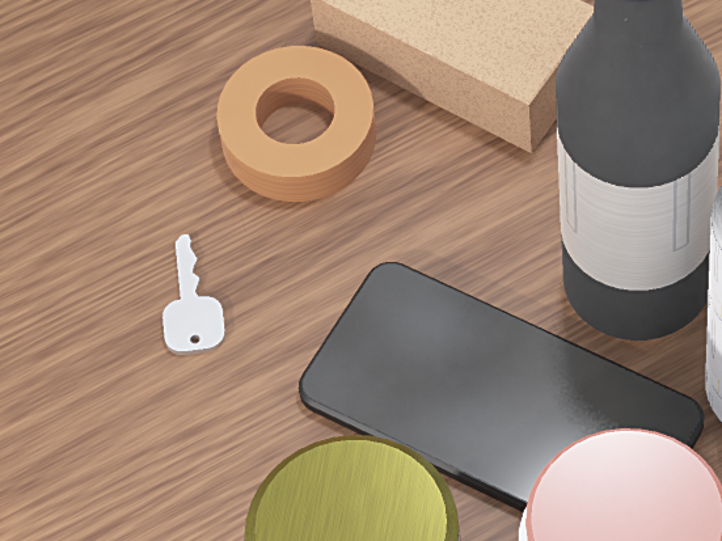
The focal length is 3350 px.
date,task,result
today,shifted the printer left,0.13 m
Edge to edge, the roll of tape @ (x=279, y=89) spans 0.06 m.
